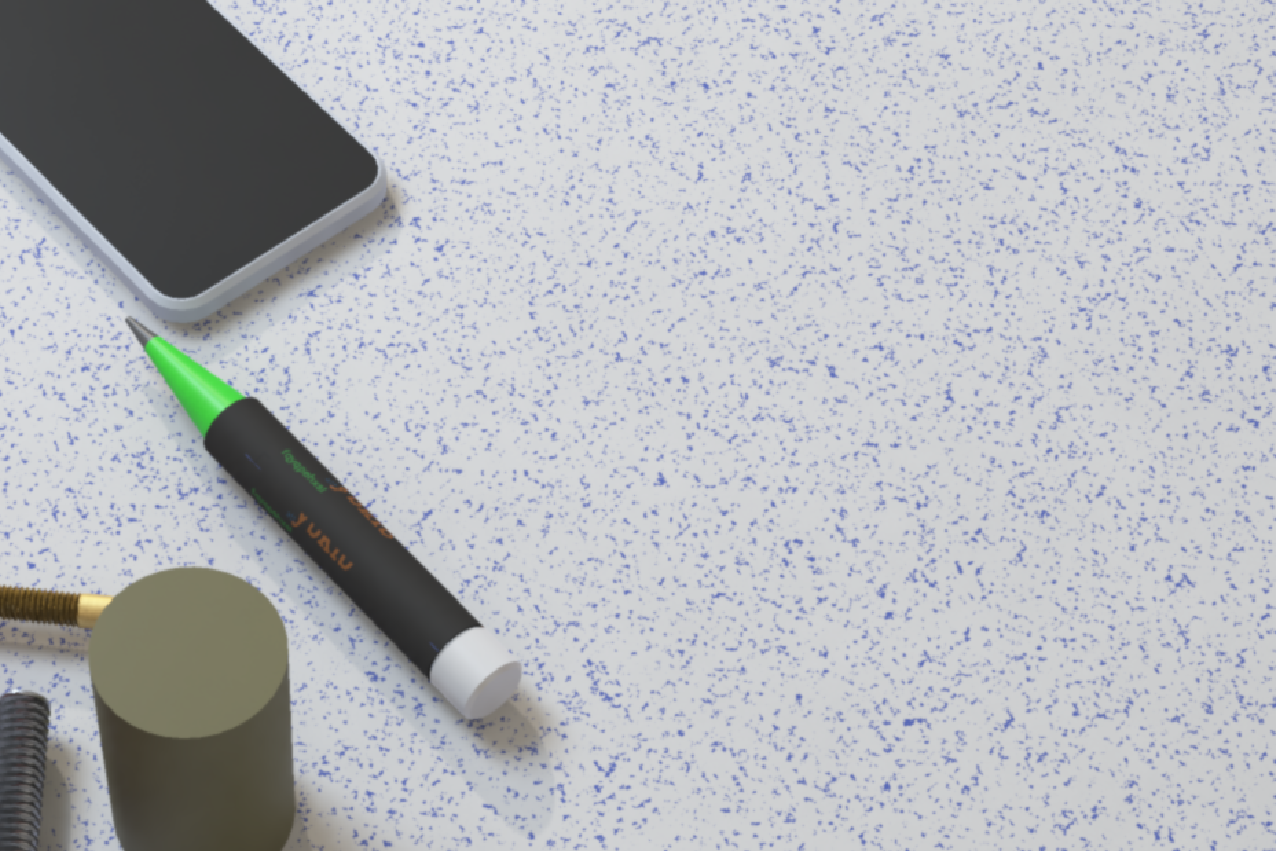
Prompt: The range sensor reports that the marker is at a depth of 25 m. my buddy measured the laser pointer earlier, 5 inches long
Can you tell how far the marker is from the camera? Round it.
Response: I think there's been a mix-up: it looks like 25 inches, not 25 m.

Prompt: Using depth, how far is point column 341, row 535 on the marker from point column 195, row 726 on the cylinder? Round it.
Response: 4 inches.

